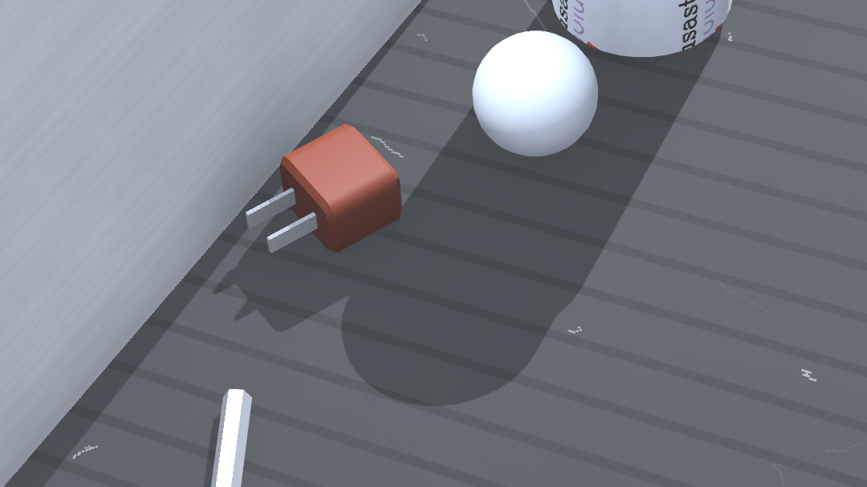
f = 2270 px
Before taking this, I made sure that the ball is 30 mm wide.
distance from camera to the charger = 534 mm
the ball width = 30 mm
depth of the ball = 537 mm
